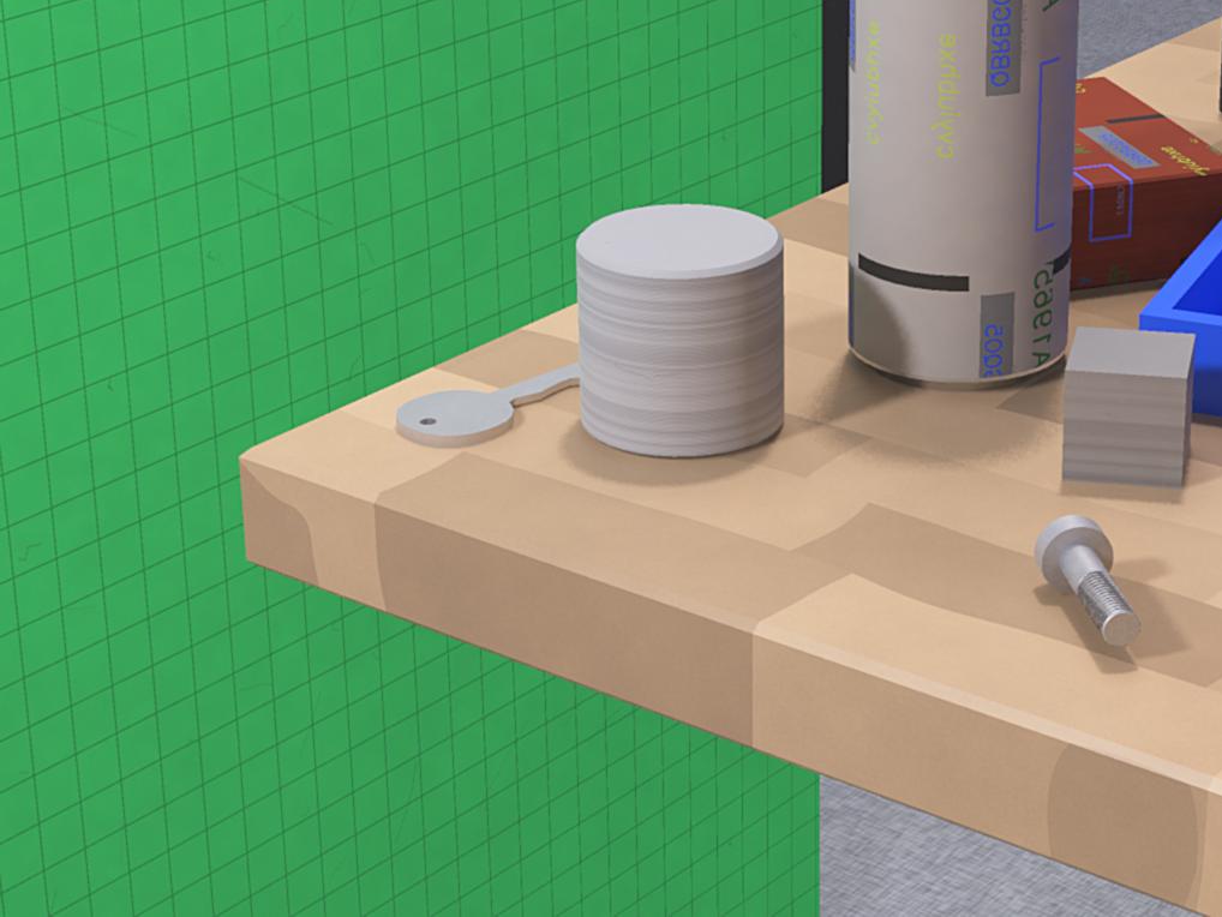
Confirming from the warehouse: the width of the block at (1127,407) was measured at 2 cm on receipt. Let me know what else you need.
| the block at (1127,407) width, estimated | 2 cm. |
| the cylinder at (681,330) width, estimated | 3 cm. |
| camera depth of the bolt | 46 cm. |
